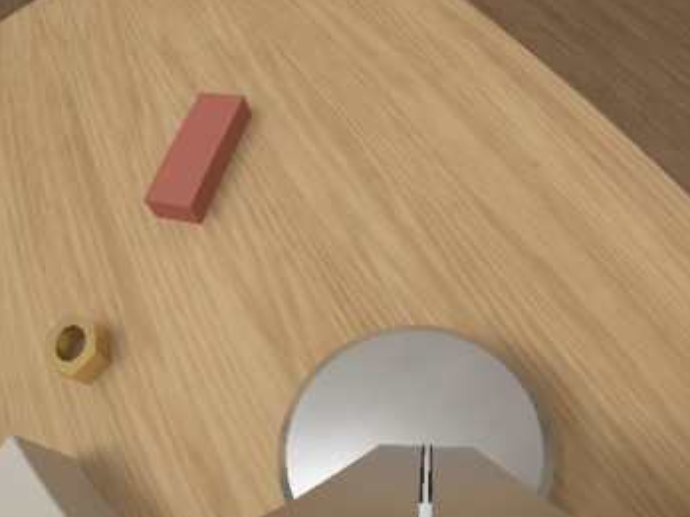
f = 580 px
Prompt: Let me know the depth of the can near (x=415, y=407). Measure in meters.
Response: 0.172 m

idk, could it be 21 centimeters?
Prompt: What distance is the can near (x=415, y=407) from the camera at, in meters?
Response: 0.172 m

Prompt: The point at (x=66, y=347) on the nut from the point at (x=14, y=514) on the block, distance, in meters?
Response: 0.085 m

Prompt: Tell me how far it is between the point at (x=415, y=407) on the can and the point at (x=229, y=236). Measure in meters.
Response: 0.124 m

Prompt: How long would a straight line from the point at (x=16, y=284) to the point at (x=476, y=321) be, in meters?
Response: 0.223 m

